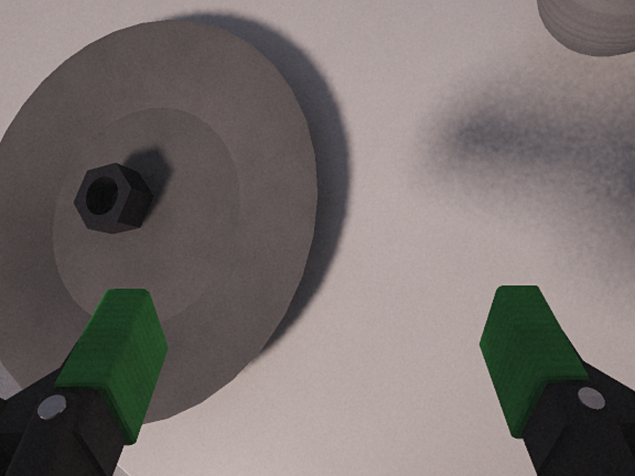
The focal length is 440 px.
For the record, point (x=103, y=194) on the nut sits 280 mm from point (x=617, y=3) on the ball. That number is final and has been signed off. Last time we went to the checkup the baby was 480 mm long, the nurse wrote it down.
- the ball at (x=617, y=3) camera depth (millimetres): 161
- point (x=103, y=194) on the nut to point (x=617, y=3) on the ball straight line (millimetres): 280
